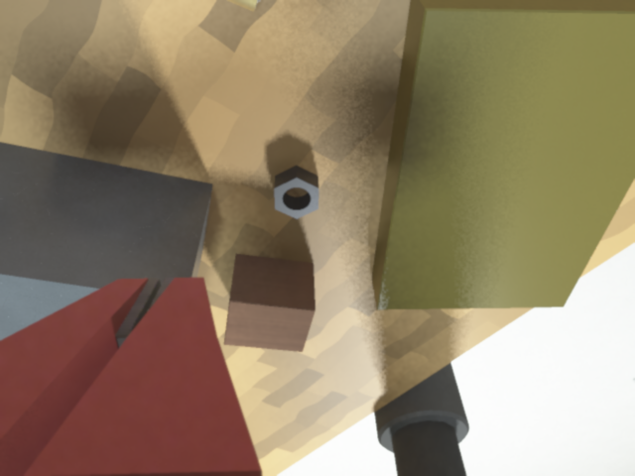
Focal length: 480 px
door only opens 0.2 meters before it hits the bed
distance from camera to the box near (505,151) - 0.24 meters
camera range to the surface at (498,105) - 0.224 meters
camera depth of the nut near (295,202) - 0.288 meters
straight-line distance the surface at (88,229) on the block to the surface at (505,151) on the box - 0.21 meters
